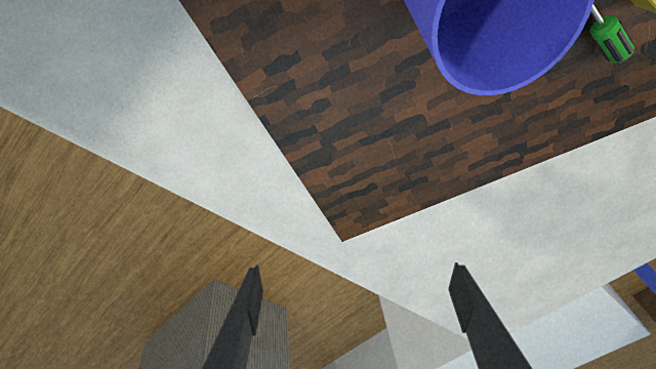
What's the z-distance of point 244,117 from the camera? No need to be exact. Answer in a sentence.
The z-distance from the camera to point 244,117 is 34 cm.
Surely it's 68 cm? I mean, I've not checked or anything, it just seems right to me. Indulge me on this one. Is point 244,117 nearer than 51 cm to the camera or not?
yes
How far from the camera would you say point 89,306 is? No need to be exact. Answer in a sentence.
The camera sees point 89,306 at a depth of 179 cm.
